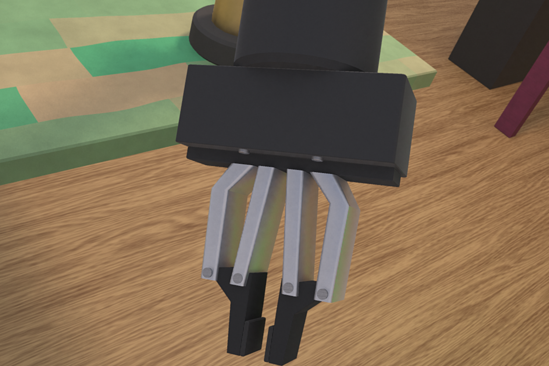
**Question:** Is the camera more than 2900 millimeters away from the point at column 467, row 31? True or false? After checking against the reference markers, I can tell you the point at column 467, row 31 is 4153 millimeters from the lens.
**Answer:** True.

